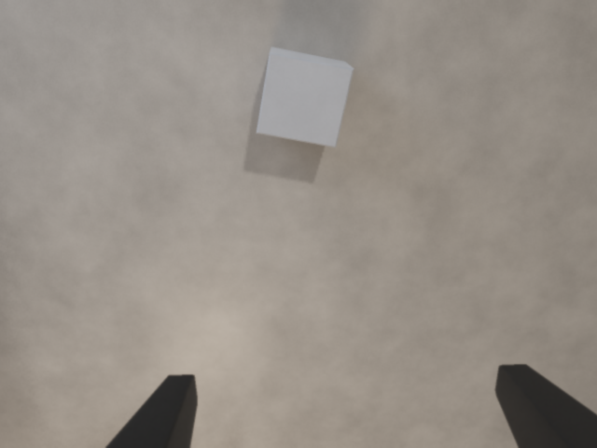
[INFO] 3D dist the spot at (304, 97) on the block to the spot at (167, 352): 300 millimetres
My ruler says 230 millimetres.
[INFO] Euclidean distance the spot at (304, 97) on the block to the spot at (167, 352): 230 millimetres
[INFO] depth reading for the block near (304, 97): 275 millimetres
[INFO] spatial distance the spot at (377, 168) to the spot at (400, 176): 17 millimetres
